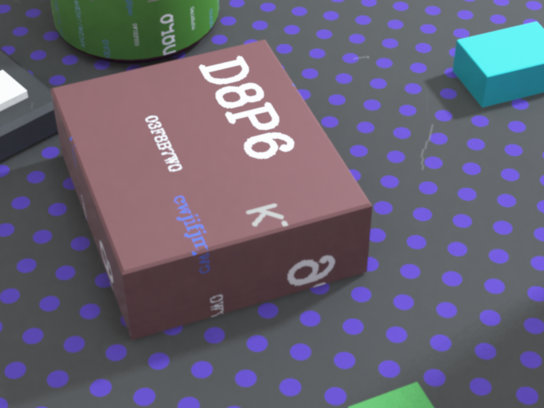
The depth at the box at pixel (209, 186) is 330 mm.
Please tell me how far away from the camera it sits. 330 mm
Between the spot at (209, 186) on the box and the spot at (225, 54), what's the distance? roughly 66 mm
